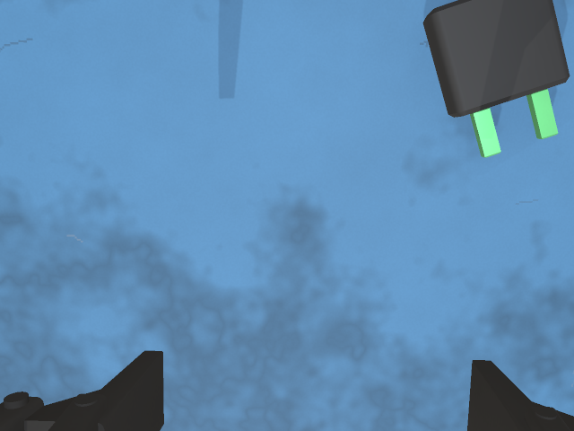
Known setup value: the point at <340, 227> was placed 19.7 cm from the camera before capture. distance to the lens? The depth is 19.7 cm.
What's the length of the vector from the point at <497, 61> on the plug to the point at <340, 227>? I get 8.6 cm.
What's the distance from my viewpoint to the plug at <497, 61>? That's 16.7 cm.
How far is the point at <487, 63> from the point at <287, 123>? I get 7.8 cm.
